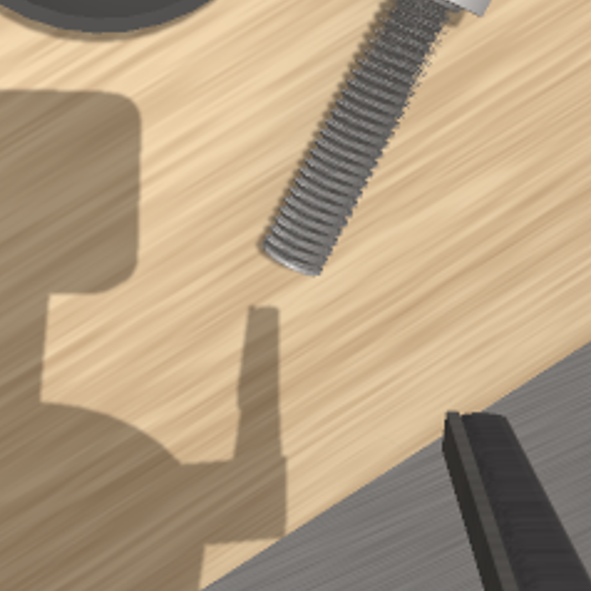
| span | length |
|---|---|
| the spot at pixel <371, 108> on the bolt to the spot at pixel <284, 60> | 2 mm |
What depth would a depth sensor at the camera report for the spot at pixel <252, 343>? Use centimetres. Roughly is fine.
28 cm.
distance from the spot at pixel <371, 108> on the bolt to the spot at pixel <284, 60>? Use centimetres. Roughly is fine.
About 2 cm, going by the photo. Is 2 mm a typo?
